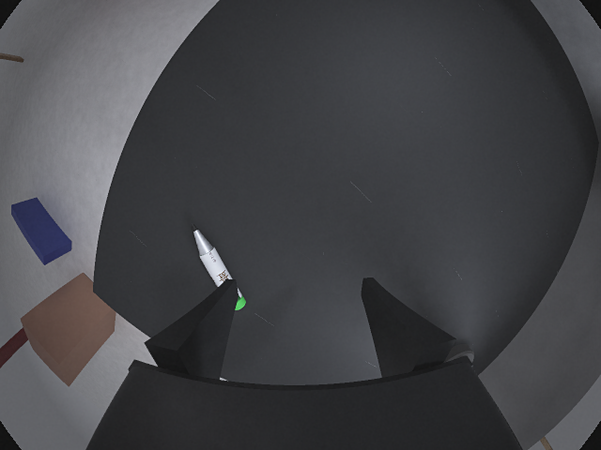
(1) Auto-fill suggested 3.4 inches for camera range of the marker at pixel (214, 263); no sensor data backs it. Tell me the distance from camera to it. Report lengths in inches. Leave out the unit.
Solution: 7.2
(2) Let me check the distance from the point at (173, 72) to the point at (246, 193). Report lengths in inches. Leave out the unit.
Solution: 5.5
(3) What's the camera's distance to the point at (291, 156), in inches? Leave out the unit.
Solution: 6.9
